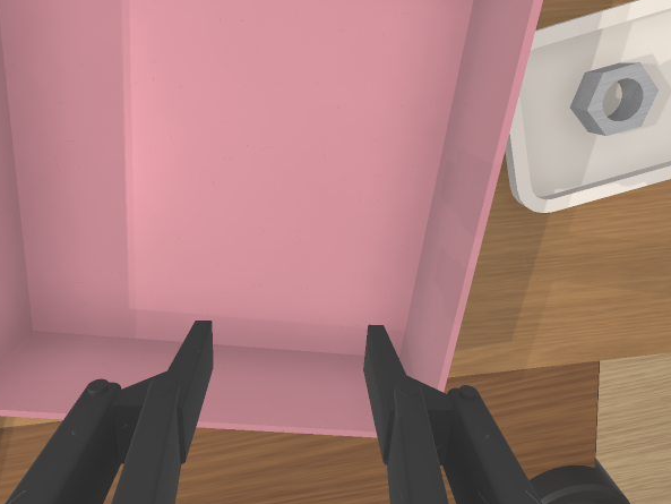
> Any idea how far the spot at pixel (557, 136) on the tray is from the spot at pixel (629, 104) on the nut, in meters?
about 0.037 m
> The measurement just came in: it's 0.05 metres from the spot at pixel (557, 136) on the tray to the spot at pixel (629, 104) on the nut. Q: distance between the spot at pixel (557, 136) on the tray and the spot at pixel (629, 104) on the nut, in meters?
0.05 m
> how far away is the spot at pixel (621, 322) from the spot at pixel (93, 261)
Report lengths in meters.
about 0.448 m
